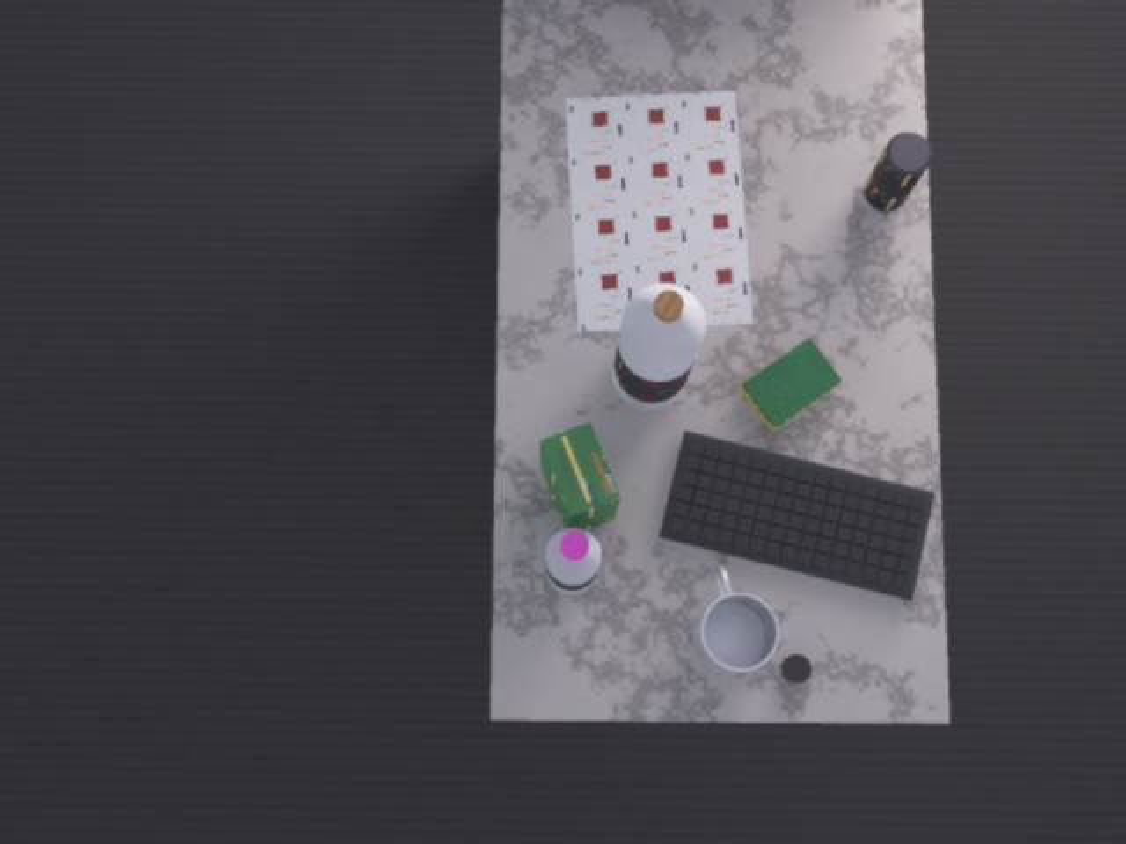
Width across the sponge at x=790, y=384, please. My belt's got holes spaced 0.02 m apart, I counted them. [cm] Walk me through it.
Distance ≈ 183.3 cm
Endpoints: (774, 361), (807, 407)
Size in the image = sqrt((807 - 774)^2 + (407 - 361)^2) = 57 px
Focal length ≈ 1560 px
Real size = distance * size in the image / focal length = 183.3 * 57 / 1560 = 6.7 cm
